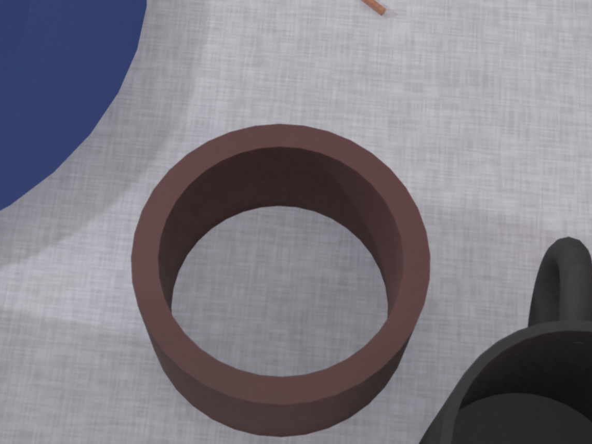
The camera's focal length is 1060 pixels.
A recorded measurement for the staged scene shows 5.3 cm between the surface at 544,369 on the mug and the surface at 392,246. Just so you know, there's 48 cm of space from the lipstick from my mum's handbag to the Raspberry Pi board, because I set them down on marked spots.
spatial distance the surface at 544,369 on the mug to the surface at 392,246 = 5.3 cm.
